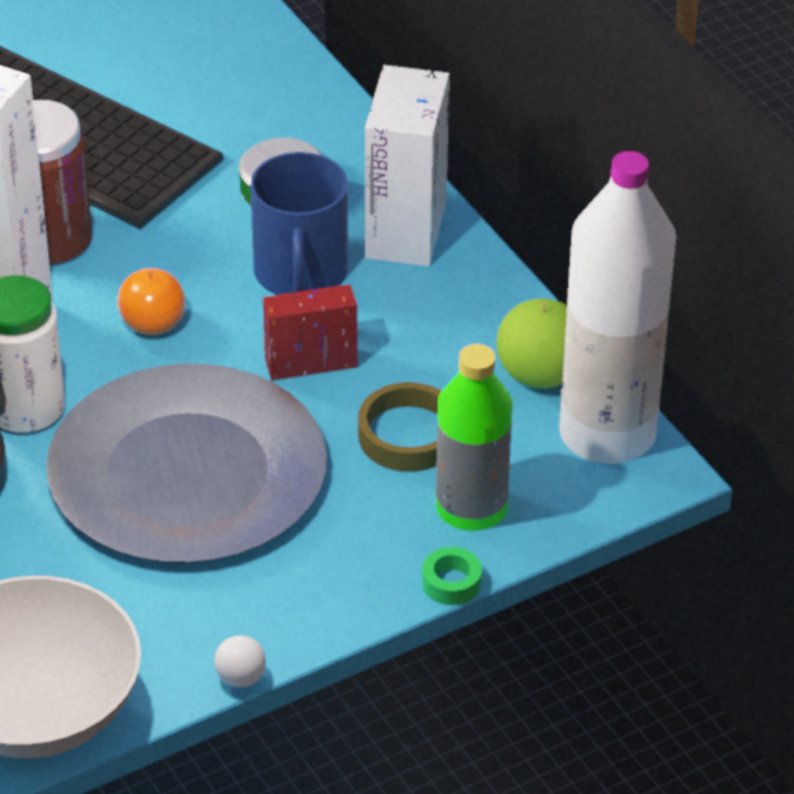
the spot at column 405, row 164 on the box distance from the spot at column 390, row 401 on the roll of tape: 0.23 m
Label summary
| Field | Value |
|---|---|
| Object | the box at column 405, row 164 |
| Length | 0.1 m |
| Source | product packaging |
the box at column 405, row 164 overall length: 0.1 m
